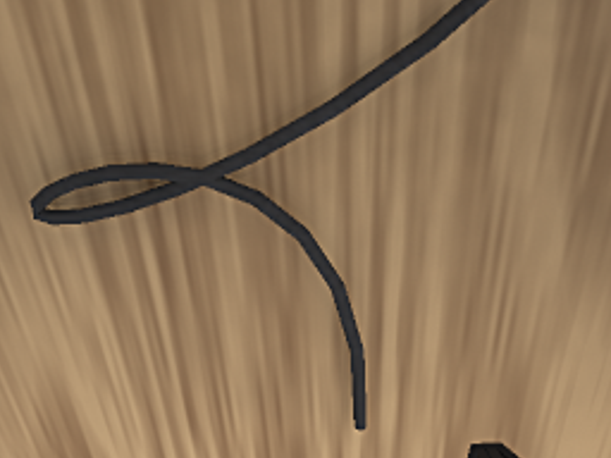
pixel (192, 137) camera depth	16 cm
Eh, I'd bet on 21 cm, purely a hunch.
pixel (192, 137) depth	16 cm
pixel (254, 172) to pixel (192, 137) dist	1.8 cm
